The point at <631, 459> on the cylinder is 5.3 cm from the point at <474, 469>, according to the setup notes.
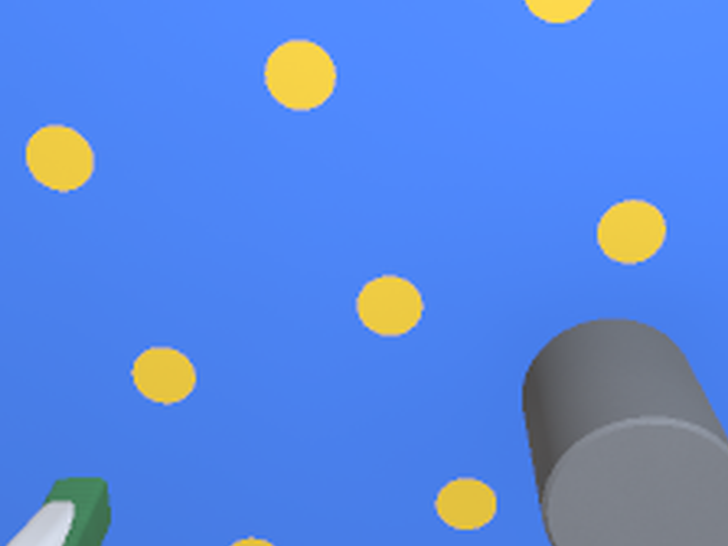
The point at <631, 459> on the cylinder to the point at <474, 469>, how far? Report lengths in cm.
5.3
